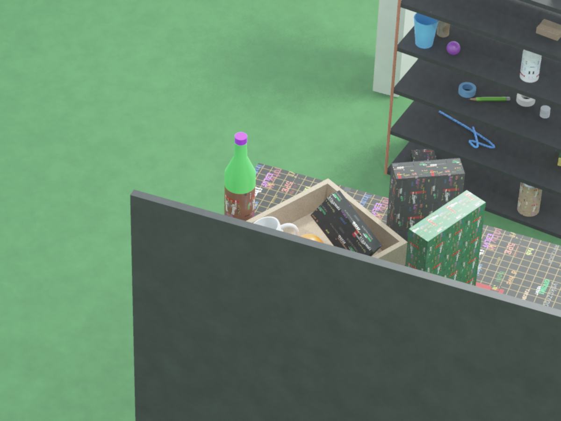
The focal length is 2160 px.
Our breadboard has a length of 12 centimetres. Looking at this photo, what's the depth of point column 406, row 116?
Around 658 centimetres
